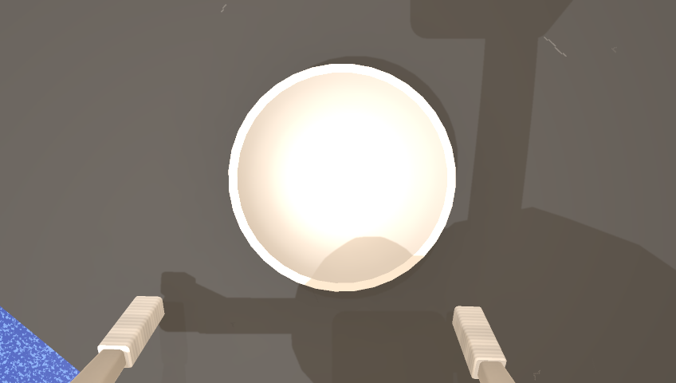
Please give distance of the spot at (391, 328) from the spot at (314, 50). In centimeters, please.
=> 11.7 cm.
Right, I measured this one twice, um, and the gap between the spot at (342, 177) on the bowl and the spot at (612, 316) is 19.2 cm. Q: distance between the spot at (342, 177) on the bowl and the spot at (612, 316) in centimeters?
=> 19.2 cm.
